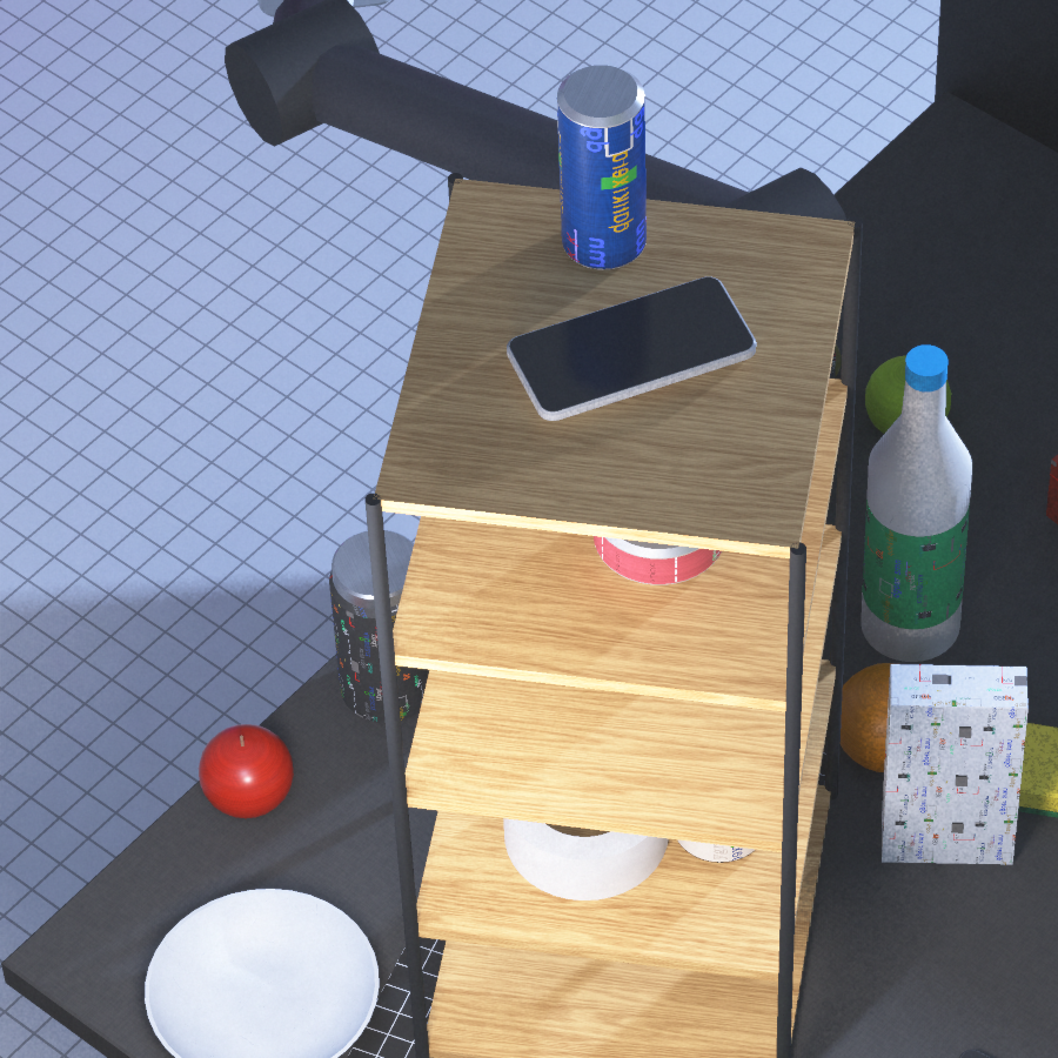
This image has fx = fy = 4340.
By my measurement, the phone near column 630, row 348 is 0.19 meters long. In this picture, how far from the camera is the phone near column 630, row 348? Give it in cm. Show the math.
Physical span = 19.0 cm (from the question)
Edges: (522, 383), (739, 313)
Apparent span = √((739 - 522)² + (383 - 313)²) = 228 px
Distance = focal length · physical span / apparent span = 4340 · 19.0 / 228 = 361.7 cm
